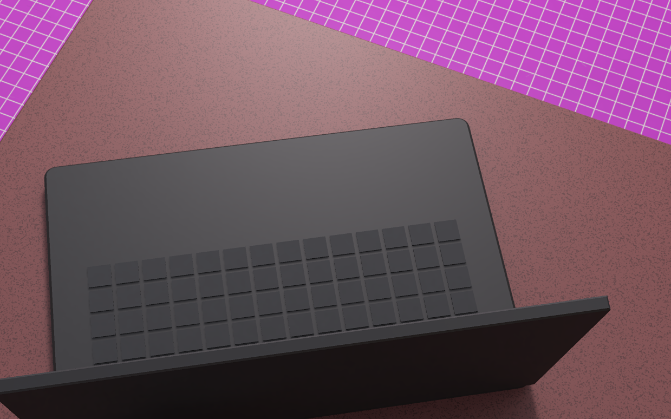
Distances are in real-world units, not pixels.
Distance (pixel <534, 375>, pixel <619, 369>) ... 8 cm.
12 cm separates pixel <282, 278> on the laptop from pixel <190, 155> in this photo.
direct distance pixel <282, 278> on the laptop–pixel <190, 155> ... 12 cm.
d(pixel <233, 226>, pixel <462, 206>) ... 16.2 cm.
